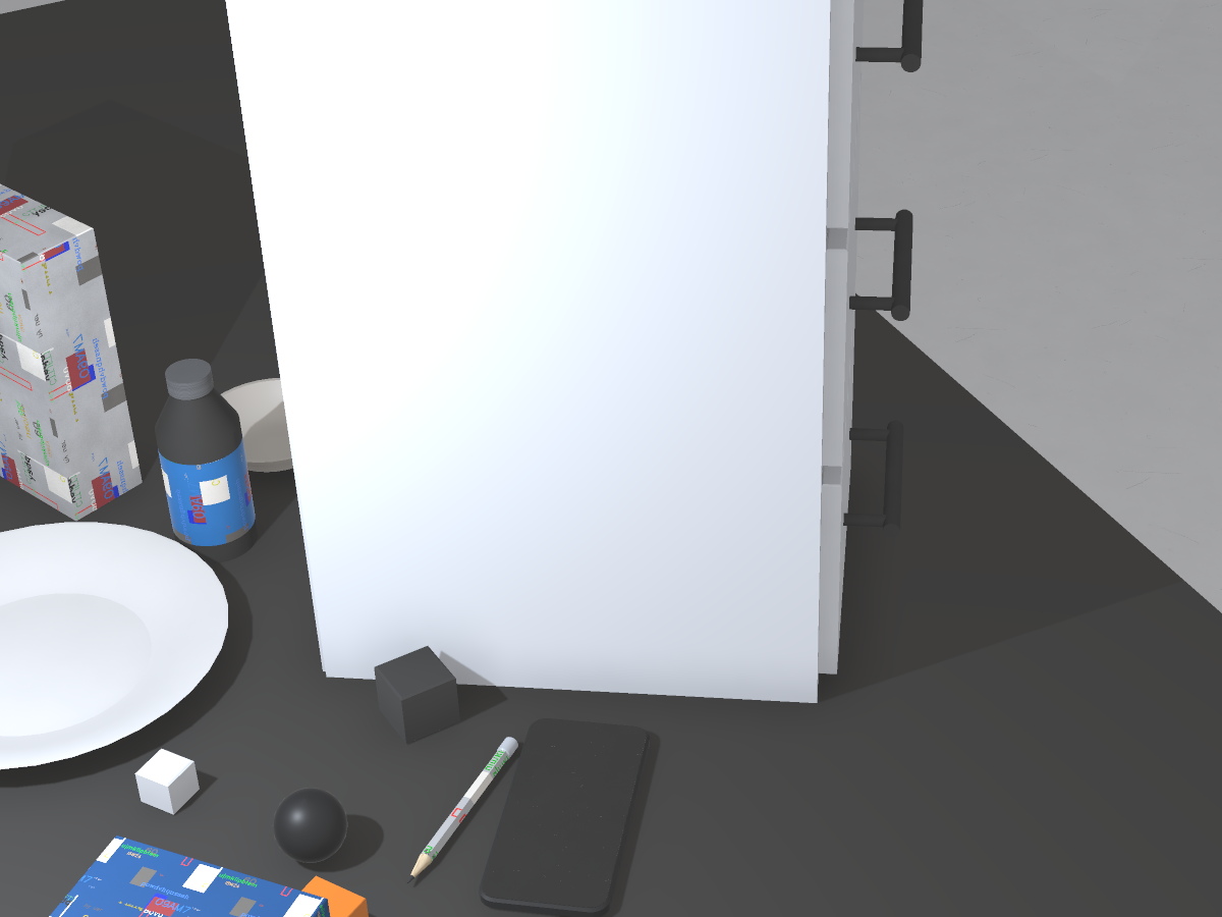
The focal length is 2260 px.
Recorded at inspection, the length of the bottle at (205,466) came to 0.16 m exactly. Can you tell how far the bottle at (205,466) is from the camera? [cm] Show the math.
True size ≈ 16.0 cm, as given
Edges: (185, 360), (221, 562)
Size in pixels = √((221 - 185)² + (562 - 360)²) = 205 px
Depth = focal length · true size / size in pixels = 2260 · 16.0 / 205 = 176.4 cm
